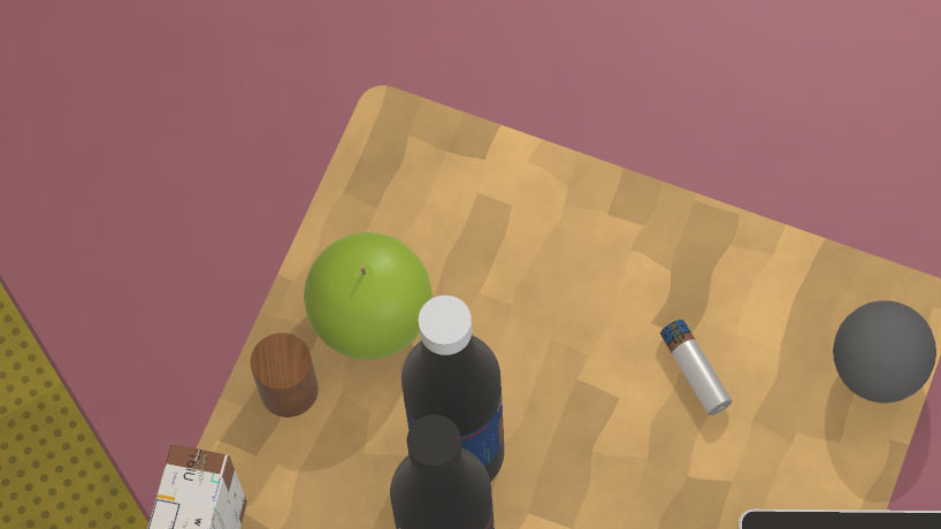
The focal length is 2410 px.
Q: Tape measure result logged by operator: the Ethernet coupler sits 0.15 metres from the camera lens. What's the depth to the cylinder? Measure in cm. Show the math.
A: Real size ≈ 3.7 cm
Edge pixels: (256, 382), (312, 367)
Apparent size = sqrt((312 - 256)^2 + (382 - 367)^2) = 58 px
Distance from the camera = focal length * real size / apparent size = 2410 * 3.7 / 58 = 153.7 cm
